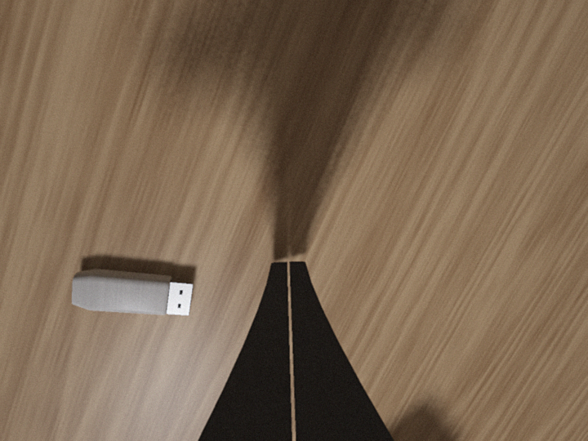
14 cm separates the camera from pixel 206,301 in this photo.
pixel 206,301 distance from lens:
14 cm
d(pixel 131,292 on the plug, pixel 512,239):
19 cm
